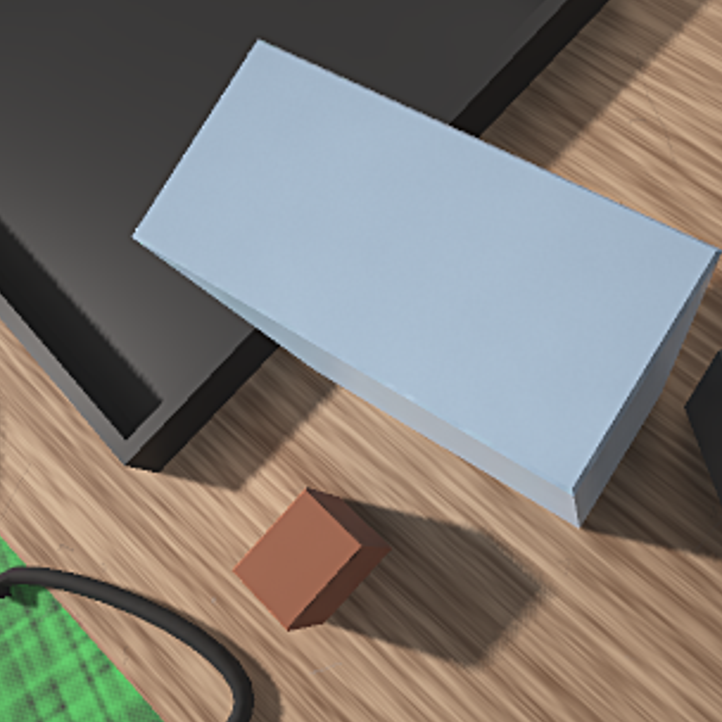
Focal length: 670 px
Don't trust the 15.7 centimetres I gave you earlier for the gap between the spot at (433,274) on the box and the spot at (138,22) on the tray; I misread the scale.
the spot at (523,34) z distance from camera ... 20.9 centimetres.
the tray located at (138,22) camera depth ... 27.9 centimetres.
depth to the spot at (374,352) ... 11.3 centimetres.
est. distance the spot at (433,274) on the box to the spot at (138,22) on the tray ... 21.6 centimetres.
